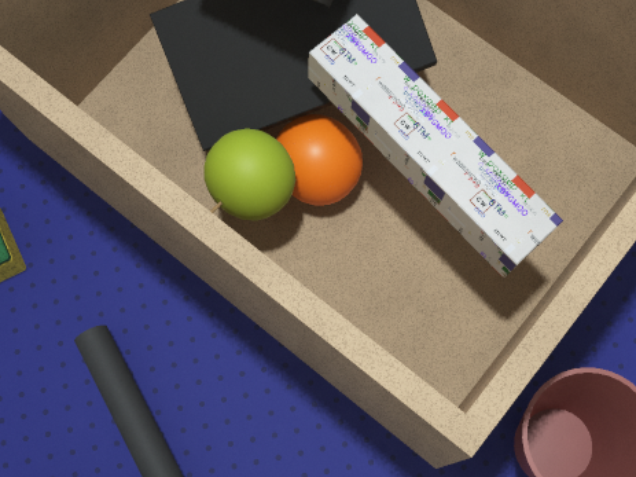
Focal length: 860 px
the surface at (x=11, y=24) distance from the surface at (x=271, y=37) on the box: 6.5 inches
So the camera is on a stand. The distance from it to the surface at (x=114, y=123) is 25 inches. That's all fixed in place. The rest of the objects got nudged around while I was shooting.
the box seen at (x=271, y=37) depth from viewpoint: 21.4 inches
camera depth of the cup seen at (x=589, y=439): 21.7 inches
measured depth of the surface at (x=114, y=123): 25 inches
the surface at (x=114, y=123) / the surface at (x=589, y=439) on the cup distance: 15.7 inches
